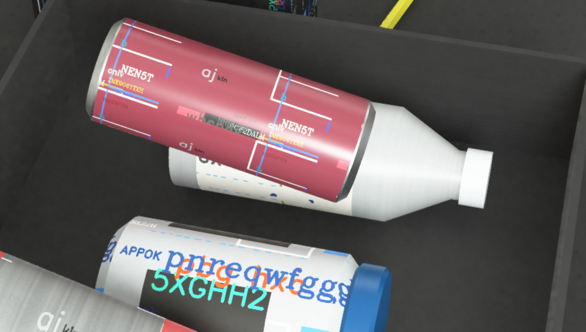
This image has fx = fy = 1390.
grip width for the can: 5.2 cm
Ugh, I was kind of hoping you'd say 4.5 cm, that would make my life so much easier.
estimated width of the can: 5.2 cm
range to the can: 65.4 cm
